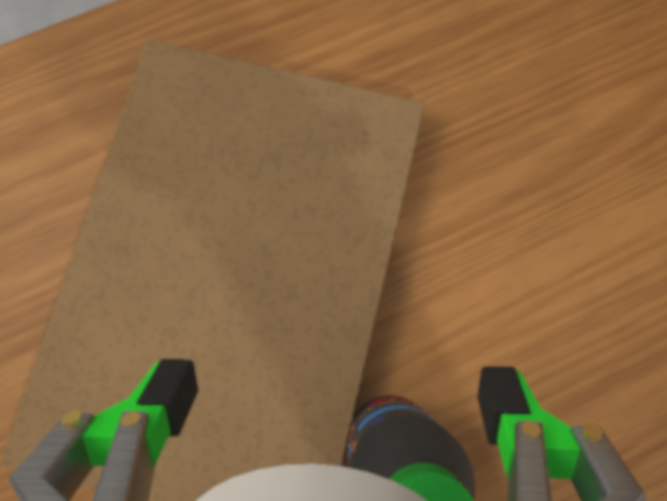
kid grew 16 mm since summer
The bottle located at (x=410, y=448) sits 185 mm from the camera.
